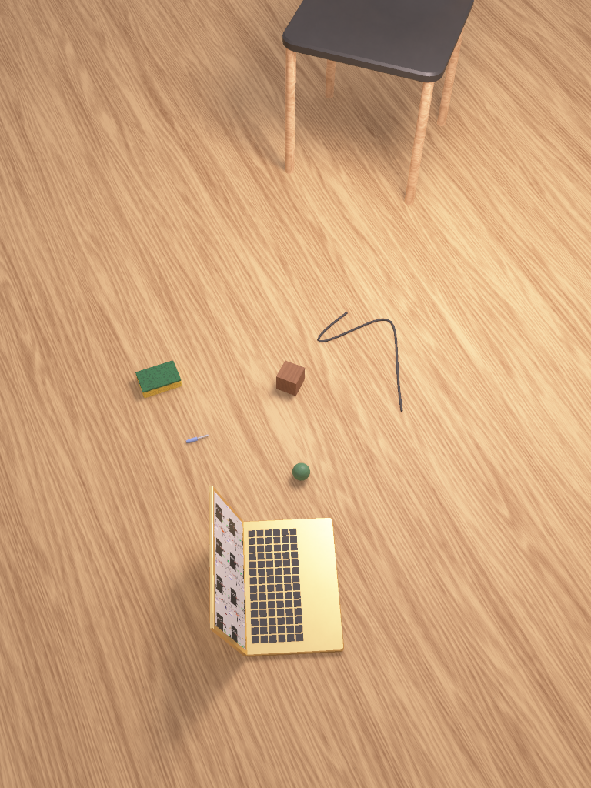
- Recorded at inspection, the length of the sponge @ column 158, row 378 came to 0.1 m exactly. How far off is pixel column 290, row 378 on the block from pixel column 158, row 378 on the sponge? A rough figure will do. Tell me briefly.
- Straight line: 0.3 m.
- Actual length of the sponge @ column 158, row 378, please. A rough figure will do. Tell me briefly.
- I'll go with the given 0.1 m.
